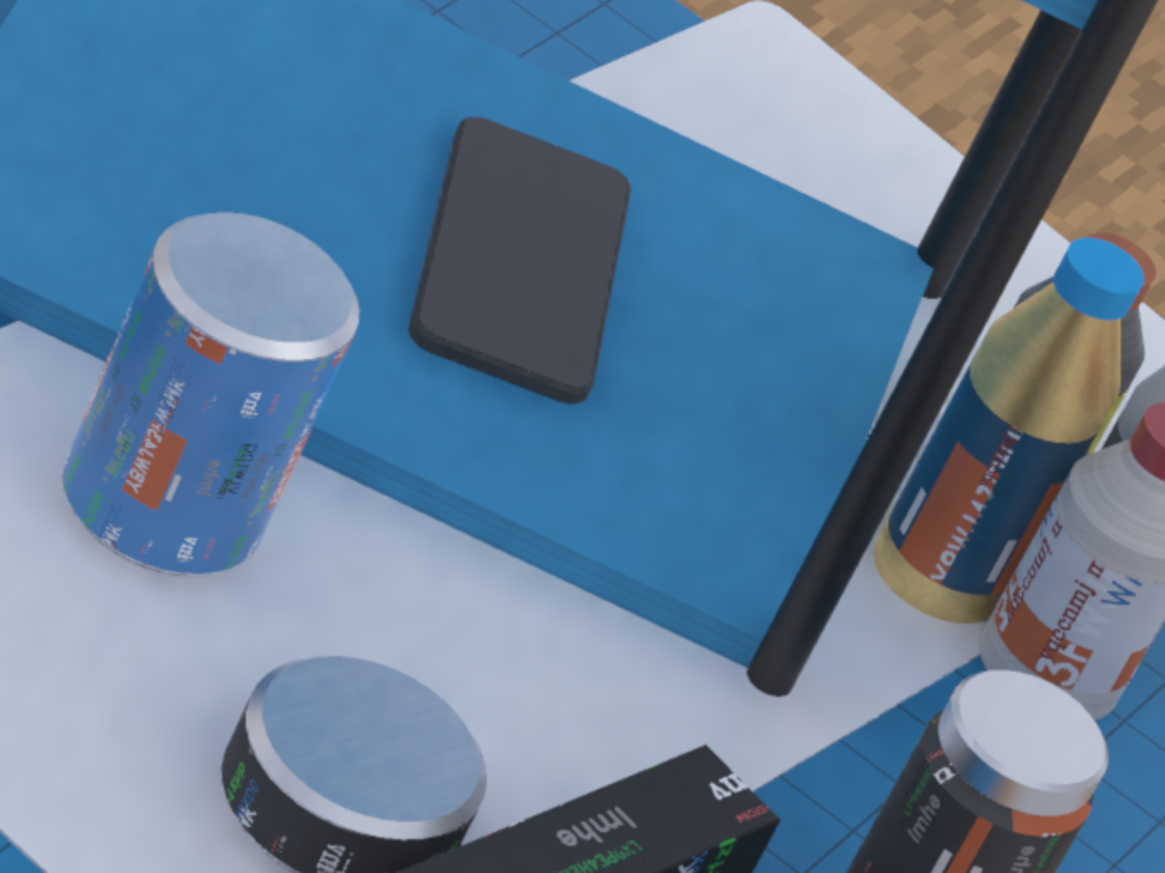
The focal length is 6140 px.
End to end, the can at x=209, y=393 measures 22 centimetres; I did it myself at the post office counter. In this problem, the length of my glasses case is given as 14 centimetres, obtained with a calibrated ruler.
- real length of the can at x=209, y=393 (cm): 22
